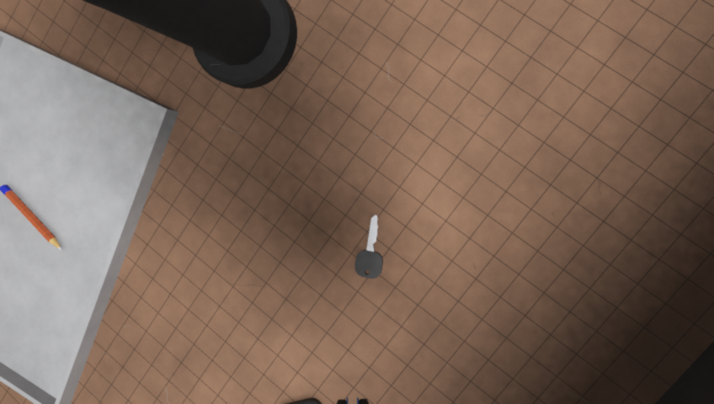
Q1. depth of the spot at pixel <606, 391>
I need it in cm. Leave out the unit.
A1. 34.1

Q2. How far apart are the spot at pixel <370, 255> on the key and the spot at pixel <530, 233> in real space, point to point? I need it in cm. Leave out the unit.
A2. 12.6

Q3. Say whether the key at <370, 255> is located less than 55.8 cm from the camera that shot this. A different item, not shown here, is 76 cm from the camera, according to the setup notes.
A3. Yes.

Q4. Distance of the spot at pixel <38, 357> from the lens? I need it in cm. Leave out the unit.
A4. 45.8

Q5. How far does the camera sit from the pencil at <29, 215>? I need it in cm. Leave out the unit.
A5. 44.5

